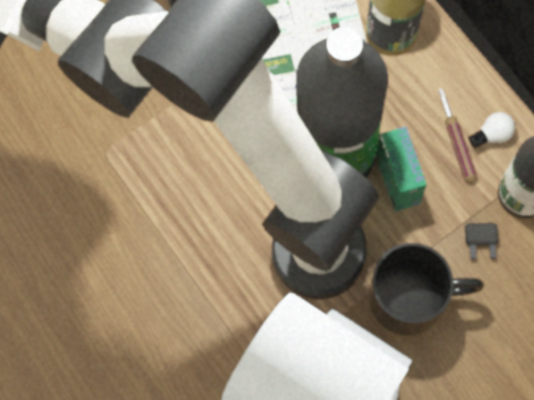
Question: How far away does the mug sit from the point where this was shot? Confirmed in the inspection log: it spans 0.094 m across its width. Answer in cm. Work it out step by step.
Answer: Physical span = 9.4 cm, as given
Endpoints: (374, 314), (446, 261)
Apparent span = √((446 − 374)² + (314 − 261)²) = 89 px
Focal length ≈ 1100 px
Distance from the camera = focal length × physical span / apparent span = 1100 × 9.4 / 89 = 116.2 cm
